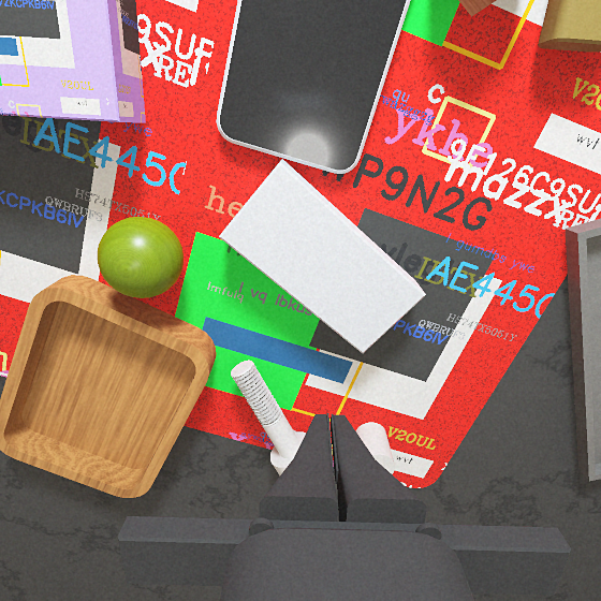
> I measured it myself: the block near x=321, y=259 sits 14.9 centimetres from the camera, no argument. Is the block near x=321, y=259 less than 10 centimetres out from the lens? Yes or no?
No
